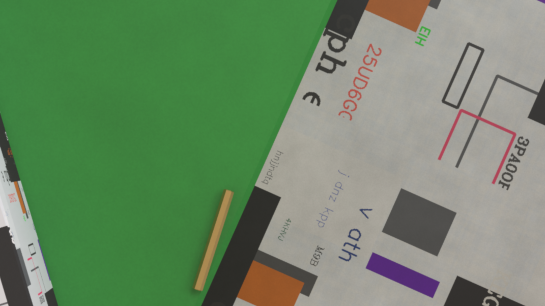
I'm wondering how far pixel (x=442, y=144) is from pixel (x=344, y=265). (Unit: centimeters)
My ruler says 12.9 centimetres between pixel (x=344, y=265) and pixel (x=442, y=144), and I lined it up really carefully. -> 12.9 centimetres
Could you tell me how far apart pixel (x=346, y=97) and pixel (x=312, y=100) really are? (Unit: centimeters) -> 2.8 centimetres
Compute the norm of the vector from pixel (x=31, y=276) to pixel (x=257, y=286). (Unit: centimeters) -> 86.5 centimetres
